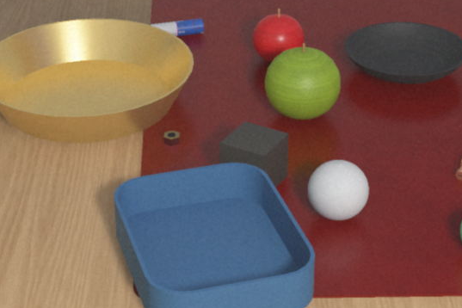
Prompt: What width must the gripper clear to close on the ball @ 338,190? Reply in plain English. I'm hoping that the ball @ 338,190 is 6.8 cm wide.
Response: In reality, the ball @ 338,190 is 5.5 cm wide.

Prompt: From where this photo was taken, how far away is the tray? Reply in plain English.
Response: The tray is at a depth of 112.3 cm.

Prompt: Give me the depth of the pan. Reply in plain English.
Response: Seen from the camera, the pan lies at a depth of 142.6 cm.

